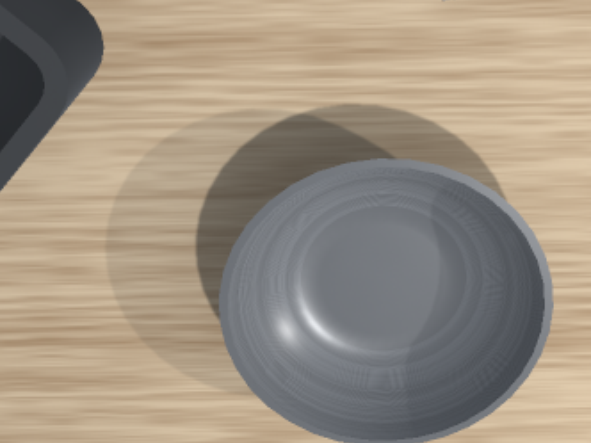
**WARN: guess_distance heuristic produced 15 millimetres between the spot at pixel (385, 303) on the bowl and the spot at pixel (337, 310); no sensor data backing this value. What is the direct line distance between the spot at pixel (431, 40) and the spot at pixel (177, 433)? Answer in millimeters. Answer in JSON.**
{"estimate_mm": 191}

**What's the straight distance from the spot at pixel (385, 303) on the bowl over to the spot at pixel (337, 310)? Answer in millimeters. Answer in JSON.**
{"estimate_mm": 18}

